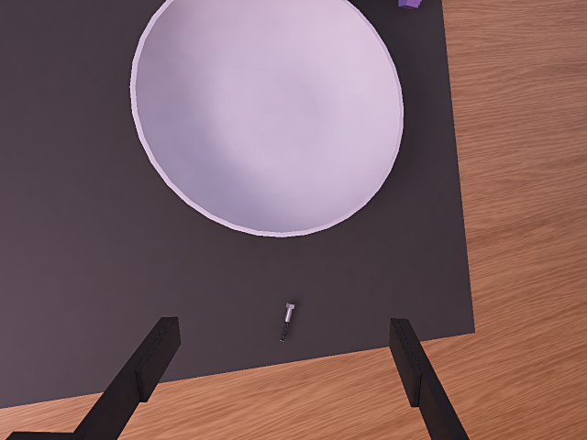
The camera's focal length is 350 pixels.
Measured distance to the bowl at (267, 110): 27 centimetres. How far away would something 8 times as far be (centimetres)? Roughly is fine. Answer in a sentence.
That would be 216 centimetres.

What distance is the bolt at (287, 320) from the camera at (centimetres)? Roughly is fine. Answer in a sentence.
The distance between the lens and the bolt at (287, 320) is 26 centimetres.

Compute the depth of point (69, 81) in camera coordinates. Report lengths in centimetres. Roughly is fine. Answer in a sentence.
The distance from the camera to point (69, 81) is 24 centimetres.

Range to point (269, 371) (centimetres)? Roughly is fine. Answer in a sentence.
Point (269, 371) is at a depth of 26 centimetres.

